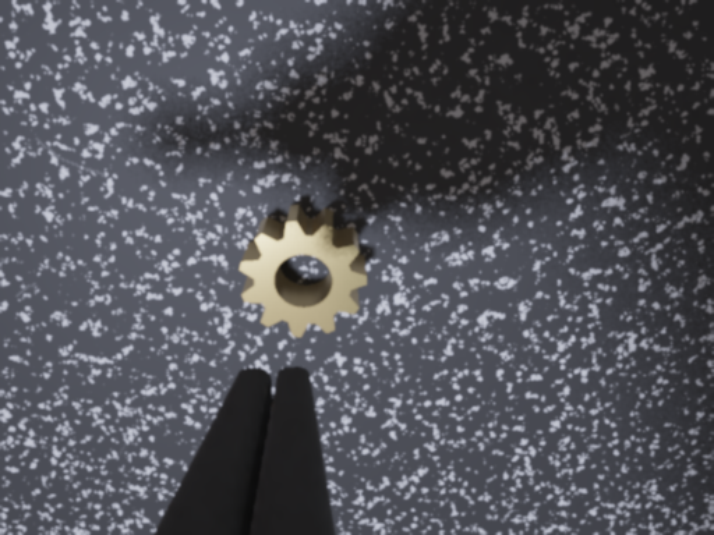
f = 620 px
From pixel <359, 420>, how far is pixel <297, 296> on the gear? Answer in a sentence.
Measured in 3D, the distance from pixel <297, 296> on the gear to pixel <359, 420> is 0.046 metres.
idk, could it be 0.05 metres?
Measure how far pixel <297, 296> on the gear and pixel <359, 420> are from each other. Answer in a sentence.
From pixel <297, 296> on the gear to pixel <359, 420> it is 0.046 metres.
